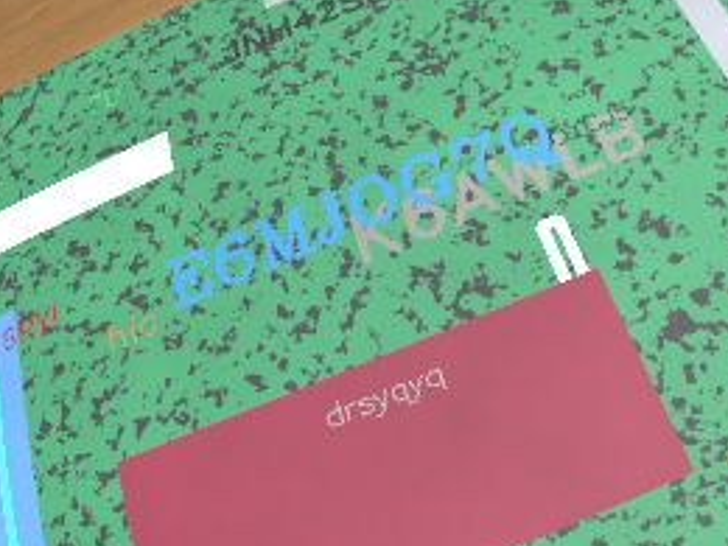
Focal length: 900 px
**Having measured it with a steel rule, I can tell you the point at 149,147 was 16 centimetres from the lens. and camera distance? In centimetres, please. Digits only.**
16

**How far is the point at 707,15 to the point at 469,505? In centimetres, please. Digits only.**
8.9

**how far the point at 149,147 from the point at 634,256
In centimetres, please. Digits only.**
8.8

